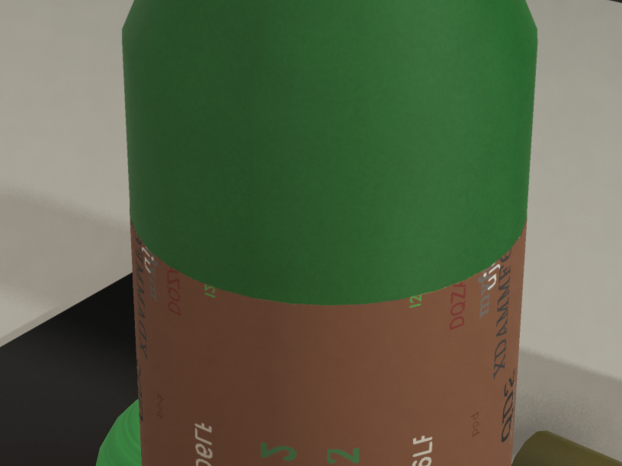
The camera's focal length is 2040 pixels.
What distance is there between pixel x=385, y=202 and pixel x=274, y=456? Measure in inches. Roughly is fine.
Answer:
2
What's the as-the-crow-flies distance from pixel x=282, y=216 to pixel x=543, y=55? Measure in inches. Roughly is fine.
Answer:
19
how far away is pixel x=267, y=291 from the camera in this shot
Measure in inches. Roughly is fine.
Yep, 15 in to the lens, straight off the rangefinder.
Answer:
15
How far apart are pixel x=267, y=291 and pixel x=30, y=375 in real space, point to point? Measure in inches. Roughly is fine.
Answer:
10
